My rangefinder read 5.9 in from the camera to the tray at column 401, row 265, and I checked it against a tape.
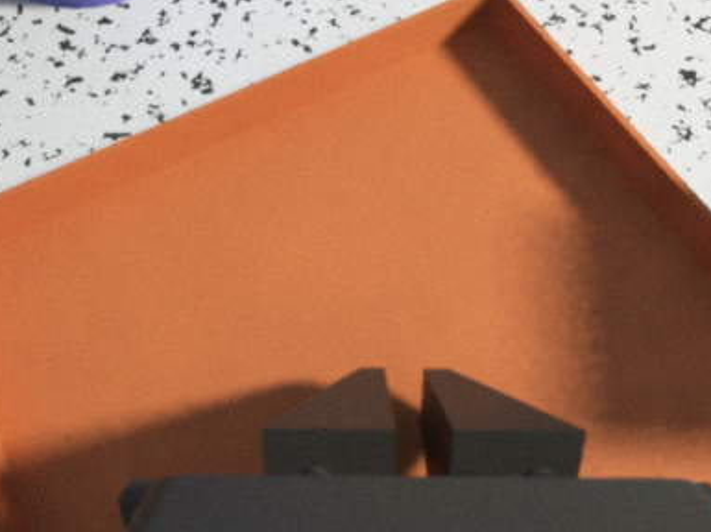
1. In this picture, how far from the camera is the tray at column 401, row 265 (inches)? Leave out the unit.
5.9
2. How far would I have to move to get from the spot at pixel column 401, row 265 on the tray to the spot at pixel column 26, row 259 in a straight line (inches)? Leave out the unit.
4
